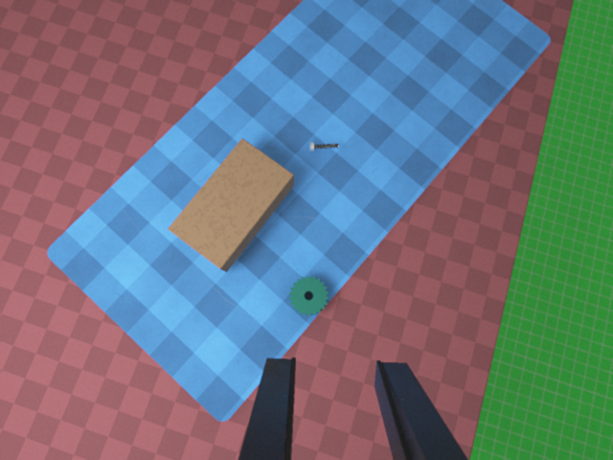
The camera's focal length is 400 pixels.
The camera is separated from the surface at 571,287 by 1165 mm.
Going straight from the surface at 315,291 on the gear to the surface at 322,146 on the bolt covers 147 mm.
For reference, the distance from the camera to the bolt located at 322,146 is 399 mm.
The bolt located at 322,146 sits 399 mm from the camera.
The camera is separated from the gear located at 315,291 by 365 mm.
